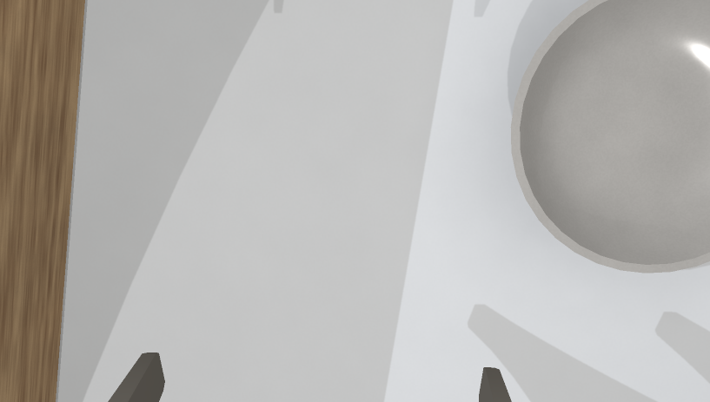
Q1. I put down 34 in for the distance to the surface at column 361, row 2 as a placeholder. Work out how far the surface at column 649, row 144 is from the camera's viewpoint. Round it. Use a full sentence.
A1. The range from the camera to the surface at column 649, row 144 is 8 in.

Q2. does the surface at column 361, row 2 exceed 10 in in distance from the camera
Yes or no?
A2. no

